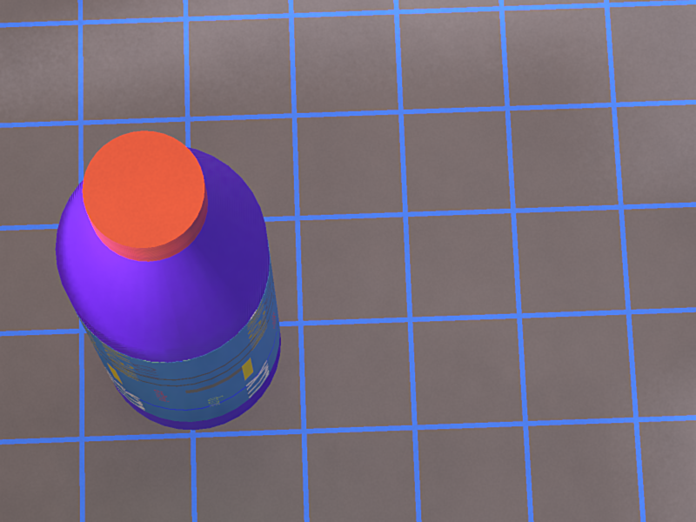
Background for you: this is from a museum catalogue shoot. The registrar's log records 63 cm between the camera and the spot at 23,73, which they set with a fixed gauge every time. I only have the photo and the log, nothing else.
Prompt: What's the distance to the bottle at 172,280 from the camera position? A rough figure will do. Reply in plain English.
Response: 48 cm from the camera.

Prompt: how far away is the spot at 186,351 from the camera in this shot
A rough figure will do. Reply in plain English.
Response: 51 cm from the camera.

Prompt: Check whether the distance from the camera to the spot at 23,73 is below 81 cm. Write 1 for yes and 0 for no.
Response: 1

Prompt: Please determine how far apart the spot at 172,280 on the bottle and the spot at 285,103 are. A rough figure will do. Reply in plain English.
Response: 16 cm

